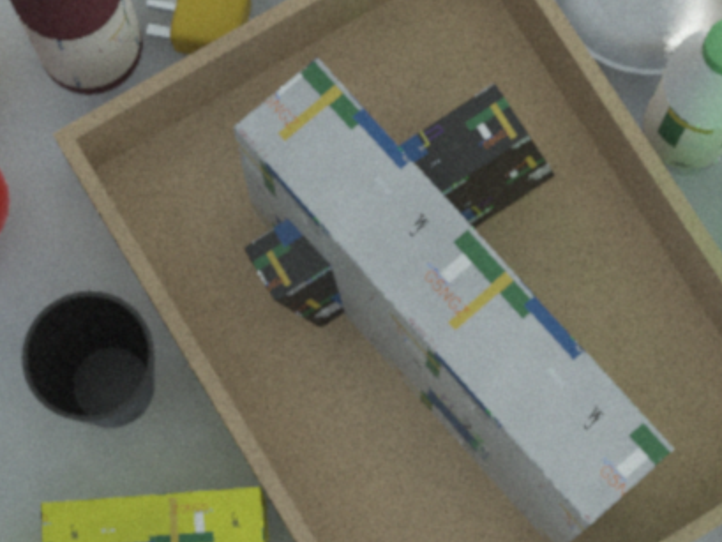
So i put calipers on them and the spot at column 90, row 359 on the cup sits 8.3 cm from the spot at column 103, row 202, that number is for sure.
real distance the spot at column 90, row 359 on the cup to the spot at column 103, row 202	8.3 cm.
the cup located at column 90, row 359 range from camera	92.8 cm.
